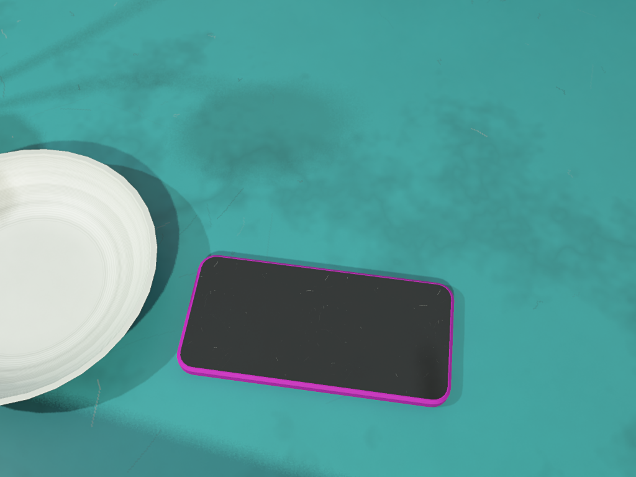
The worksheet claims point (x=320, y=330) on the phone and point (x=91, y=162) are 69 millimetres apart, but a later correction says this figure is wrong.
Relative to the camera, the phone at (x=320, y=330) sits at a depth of 355 millimetres.
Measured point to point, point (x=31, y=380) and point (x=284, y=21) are 295 millimetres apart.
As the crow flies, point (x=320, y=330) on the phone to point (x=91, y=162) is 162 millimetres.
